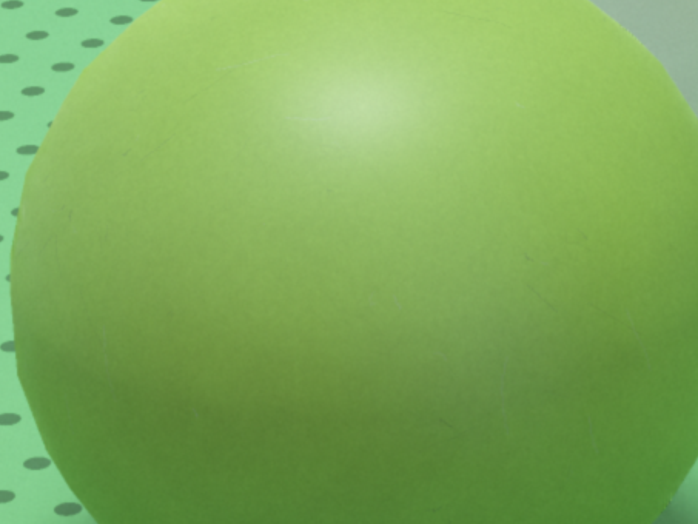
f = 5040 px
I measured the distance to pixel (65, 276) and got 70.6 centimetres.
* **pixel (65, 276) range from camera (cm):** 70.6
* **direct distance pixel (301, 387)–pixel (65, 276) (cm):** 4.2
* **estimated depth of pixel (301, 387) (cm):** 68.6
